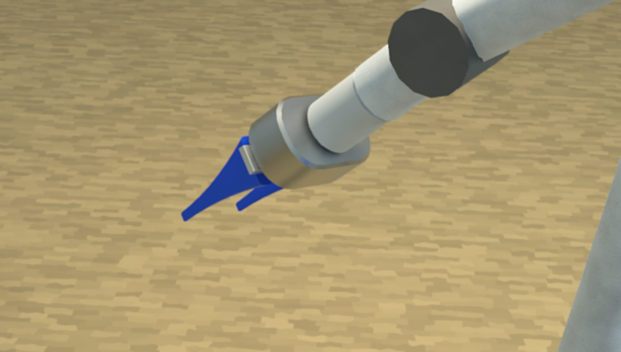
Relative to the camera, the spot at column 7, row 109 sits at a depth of 1.4 m.
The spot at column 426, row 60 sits 0.64 m from the camera.
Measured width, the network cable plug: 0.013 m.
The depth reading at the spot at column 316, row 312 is 1.05 m.
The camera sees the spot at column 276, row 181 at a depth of 0.72 m.
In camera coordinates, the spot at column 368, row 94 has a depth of 0.68 m.
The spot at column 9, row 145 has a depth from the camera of 1.32 m.
